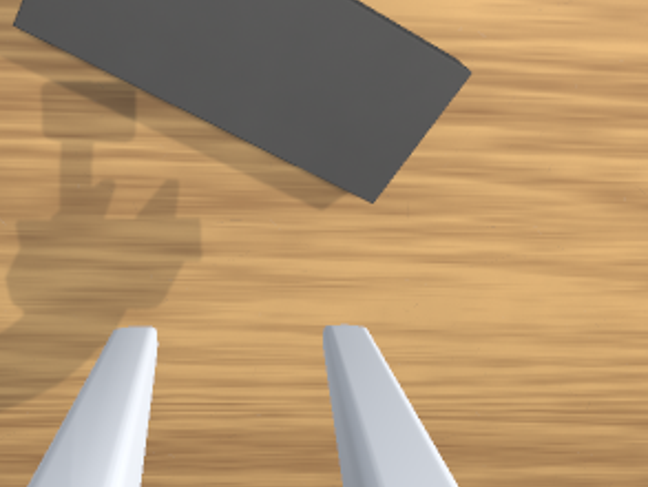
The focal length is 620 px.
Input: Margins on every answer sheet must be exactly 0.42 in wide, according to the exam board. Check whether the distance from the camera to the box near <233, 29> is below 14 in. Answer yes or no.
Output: yes
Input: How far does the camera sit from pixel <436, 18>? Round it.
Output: 12 in
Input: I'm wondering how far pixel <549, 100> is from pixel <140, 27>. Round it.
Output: 8 in
